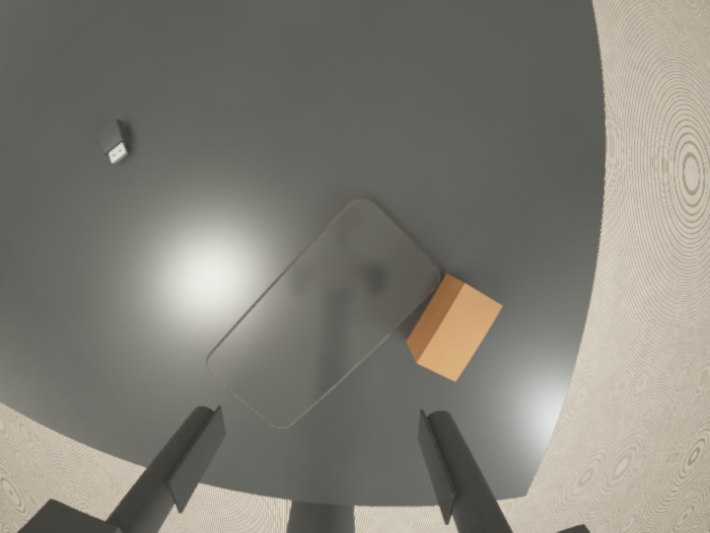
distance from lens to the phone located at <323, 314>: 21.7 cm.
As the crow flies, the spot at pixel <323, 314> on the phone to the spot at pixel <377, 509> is 112.8 cm.
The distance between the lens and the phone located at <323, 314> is 21.7 cm.
